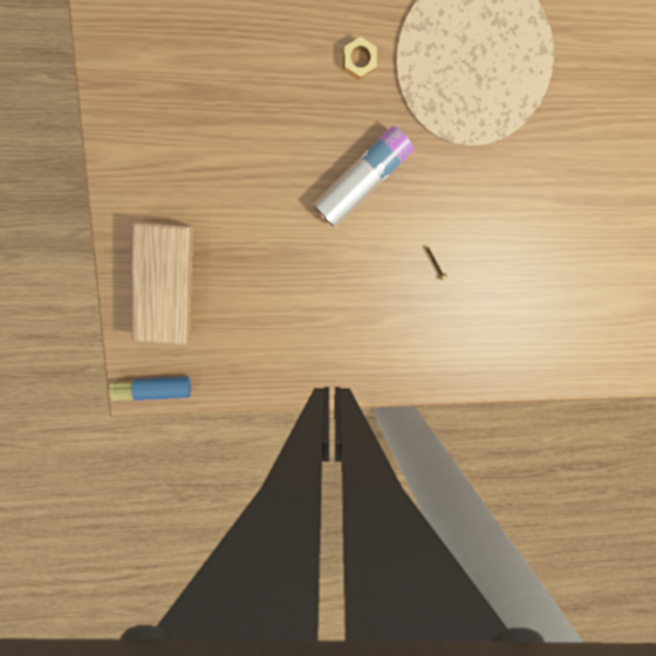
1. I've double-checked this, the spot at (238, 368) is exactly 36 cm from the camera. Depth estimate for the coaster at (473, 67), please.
32.7 cm.
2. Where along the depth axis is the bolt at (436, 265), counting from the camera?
35.4 cm.
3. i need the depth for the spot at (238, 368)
36 cm.
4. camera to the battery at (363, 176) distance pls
31.9 cm.
